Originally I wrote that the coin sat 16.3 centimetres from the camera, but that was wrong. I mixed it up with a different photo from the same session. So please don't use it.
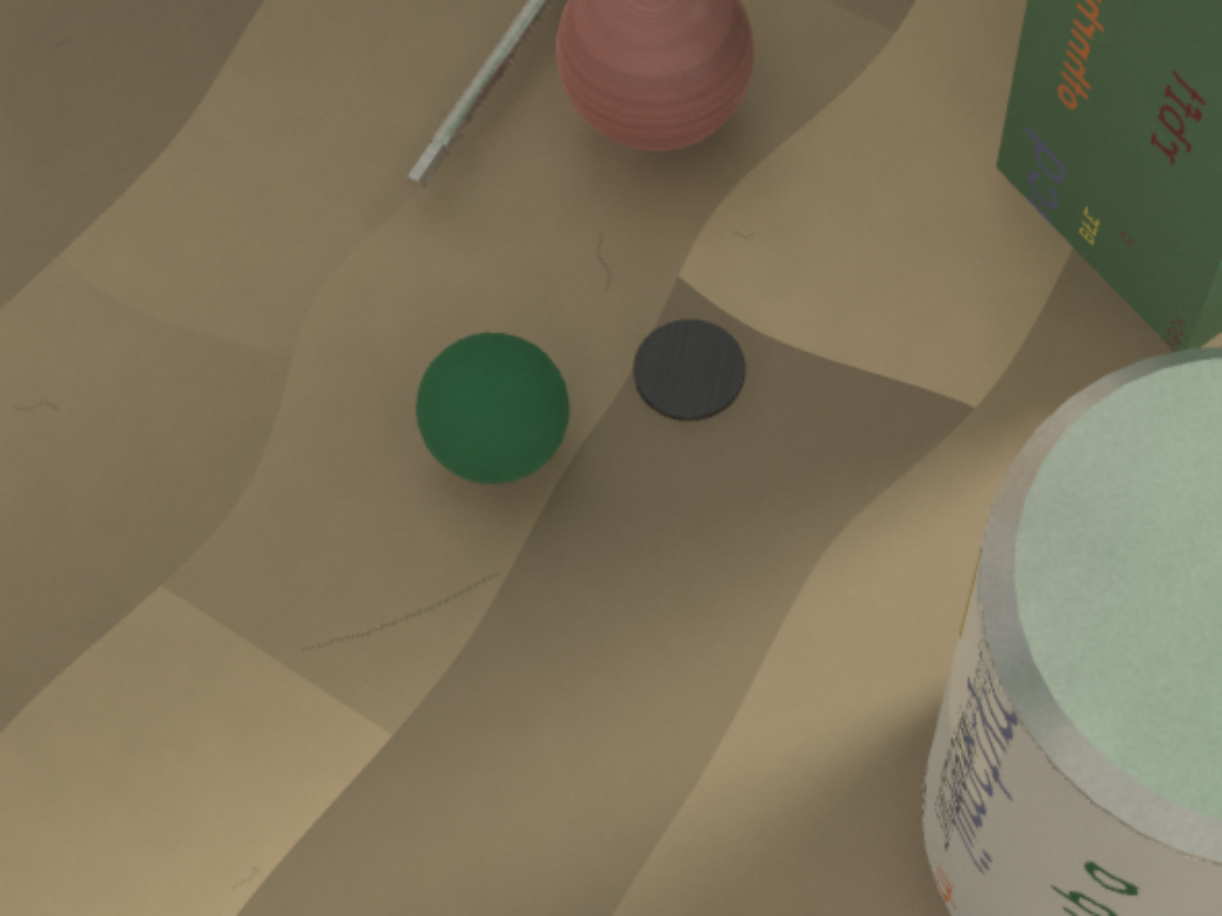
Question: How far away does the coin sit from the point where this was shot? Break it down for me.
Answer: Actual size ≈ 2.1 cm
Endpoints: (636, 379), (742, 361)
Apparent size = √((742 - 636)² + (379 - 361)²) = 108 px
Focal length ≈ 2030 px
Distance from the camera = focal length × actual size / apparent size = 2030 × 2.1 / 108 = 39.5 cm
